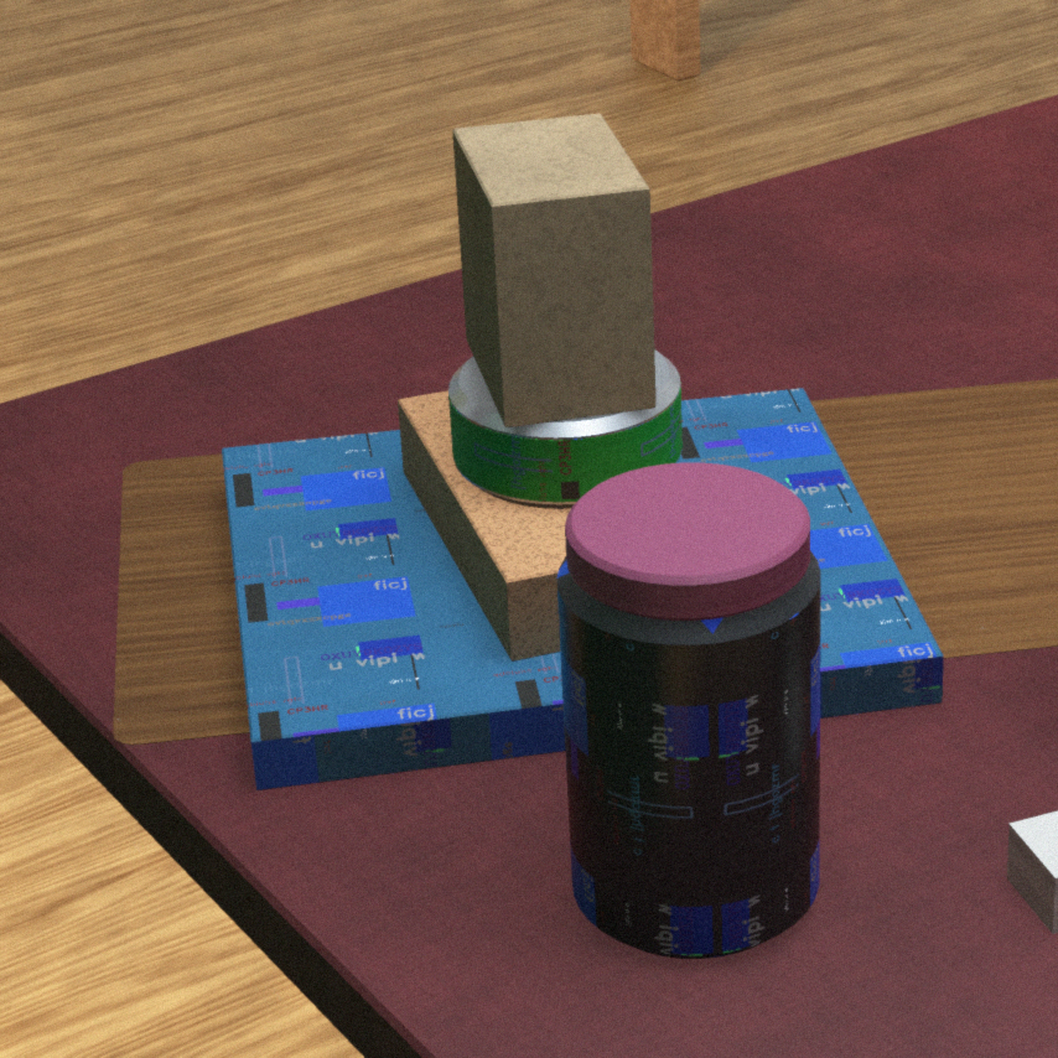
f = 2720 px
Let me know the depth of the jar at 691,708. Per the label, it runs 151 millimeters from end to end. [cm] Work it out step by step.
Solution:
Actual size ~ 15.1 cm (as stated)
Edge pixels: (688, 463), (688, 958)
Size in pixels = 958 - 463 = 495 px
Depth = focal length * actual size / size in pixels = 2720 * 15.1 / 495 = 83.0 cm
